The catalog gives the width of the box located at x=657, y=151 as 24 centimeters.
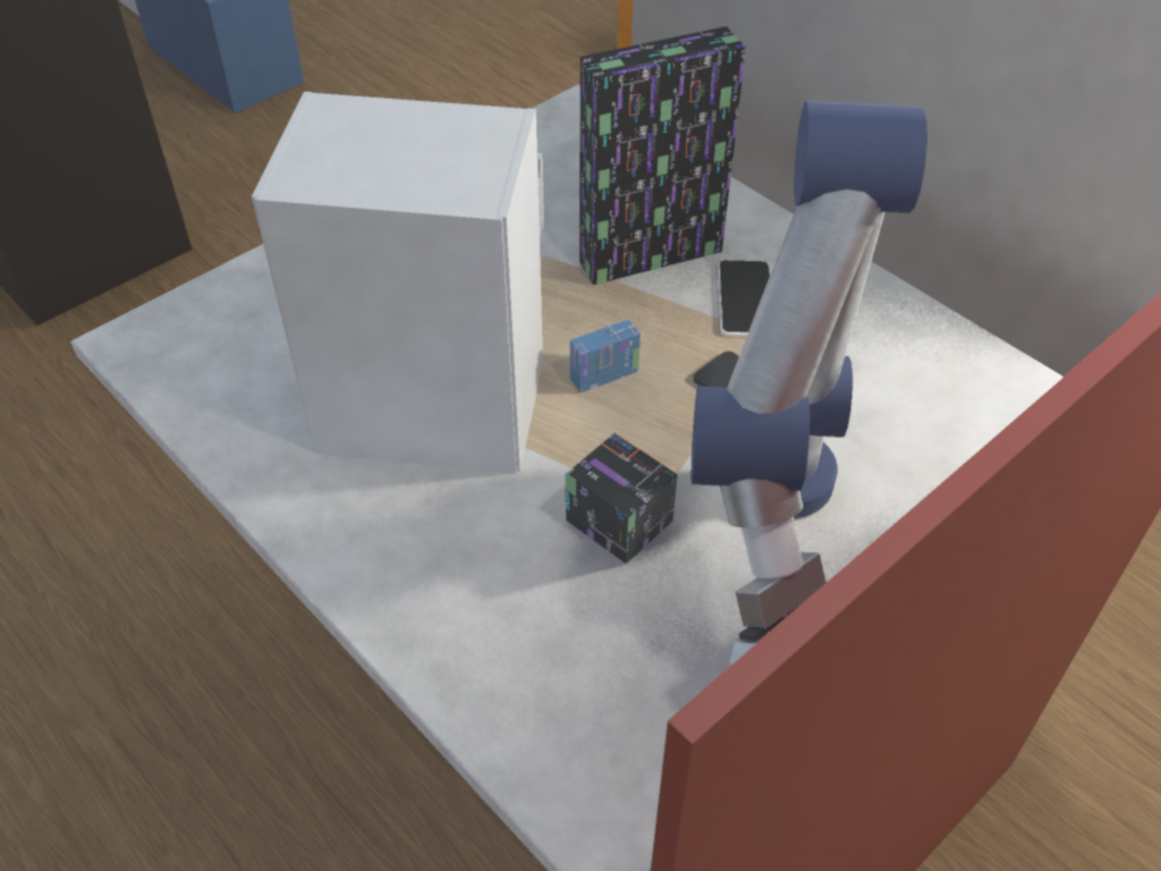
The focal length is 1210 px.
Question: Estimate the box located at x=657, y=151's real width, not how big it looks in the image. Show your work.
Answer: Real size = 24.0 cm (from the question)
There's nothing to calculate: the width is 24.0 cm.
